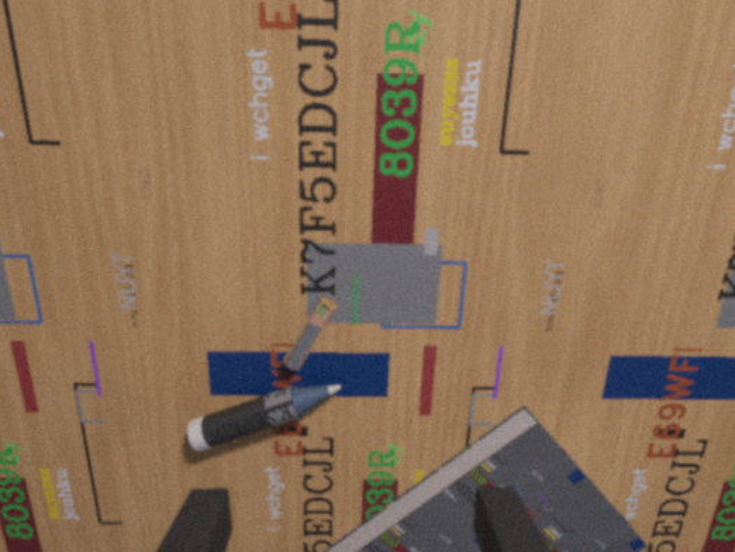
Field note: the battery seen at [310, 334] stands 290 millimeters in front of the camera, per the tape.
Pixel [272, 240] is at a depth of 285 millimeters.
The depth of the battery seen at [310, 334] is 290 millimeters.
